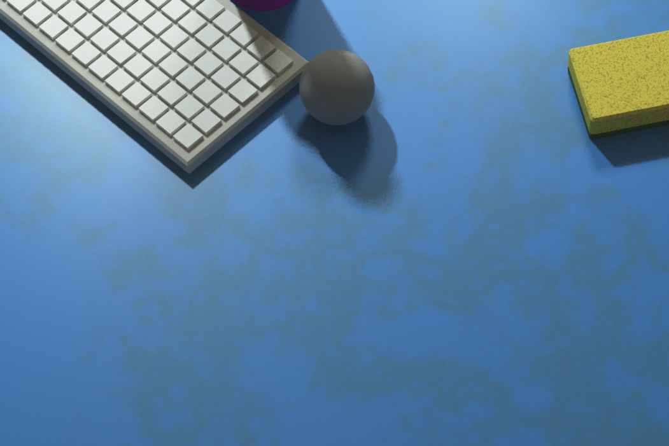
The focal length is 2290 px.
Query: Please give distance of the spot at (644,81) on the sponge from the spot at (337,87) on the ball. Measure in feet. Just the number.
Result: 0.8
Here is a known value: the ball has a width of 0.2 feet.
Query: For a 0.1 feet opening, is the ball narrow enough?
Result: No
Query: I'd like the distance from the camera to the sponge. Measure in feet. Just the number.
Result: 6.1
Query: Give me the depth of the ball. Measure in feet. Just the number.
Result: 6
